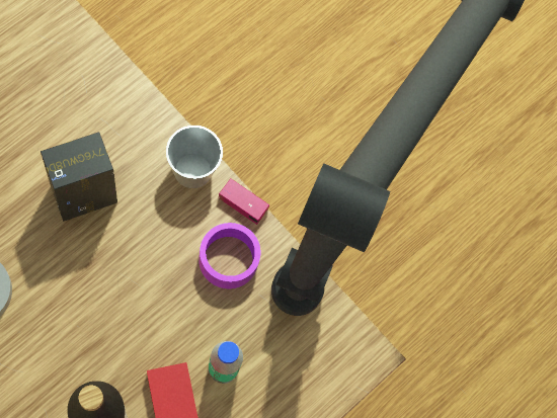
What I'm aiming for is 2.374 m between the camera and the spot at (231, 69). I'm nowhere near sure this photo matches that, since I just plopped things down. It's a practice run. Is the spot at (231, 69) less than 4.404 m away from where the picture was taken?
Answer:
yes
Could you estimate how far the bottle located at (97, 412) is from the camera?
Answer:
1.474 m
